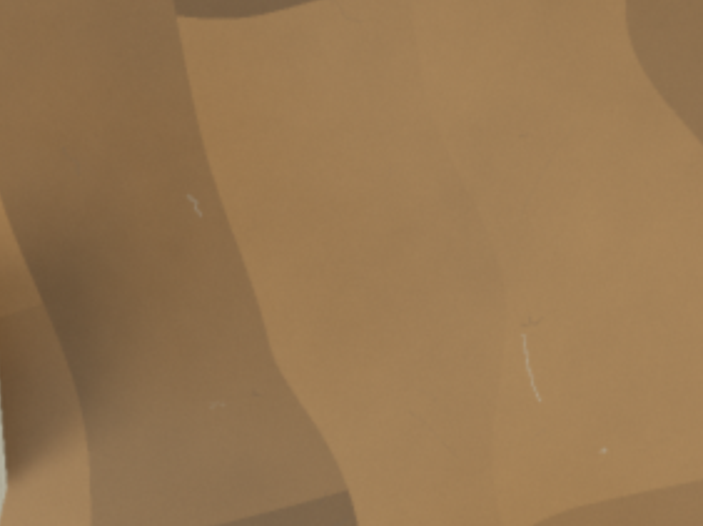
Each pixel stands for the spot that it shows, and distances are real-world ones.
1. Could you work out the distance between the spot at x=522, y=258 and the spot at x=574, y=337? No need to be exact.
2 cm
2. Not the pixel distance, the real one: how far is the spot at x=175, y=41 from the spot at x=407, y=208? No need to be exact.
5 cm
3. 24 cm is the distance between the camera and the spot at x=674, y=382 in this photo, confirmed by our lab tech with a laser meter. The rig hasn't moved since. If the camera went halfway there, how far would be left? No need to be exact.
12 cm
